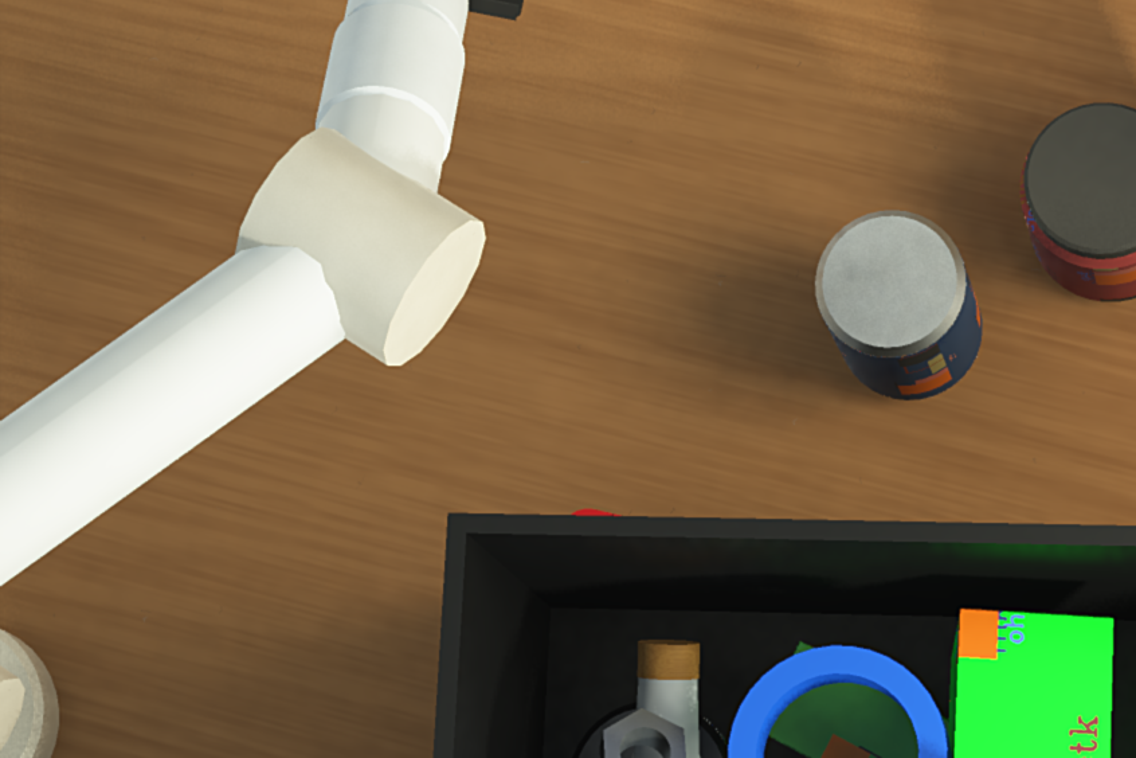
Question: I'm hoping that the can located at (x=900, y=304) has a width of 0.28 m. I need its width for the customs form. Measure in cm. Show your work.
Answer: Distance from the camera ≈ 202.6 cm
Opposite edges: (834, 338), (965, 272)
Size in pixels = sqrt((965 - 834)^2 + (338 - 272)^2) = 147 px
Focal length ≈ 4160 px
Real size = distance from the camera * size in pixels / focal length = 202.6 * 147 / 4160 = 7.2 cm
